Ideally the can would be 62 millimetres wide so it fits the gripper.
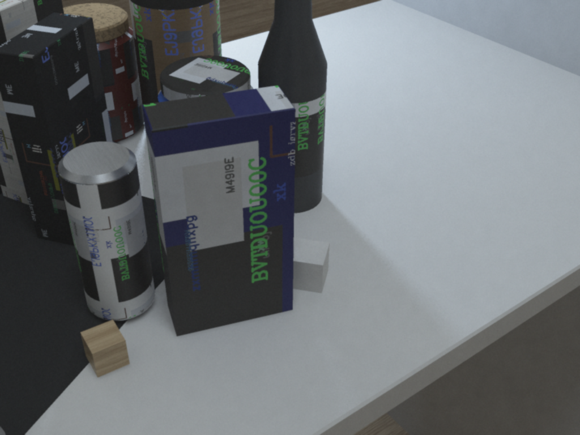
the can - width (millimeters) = 52
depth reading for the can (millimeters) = 495
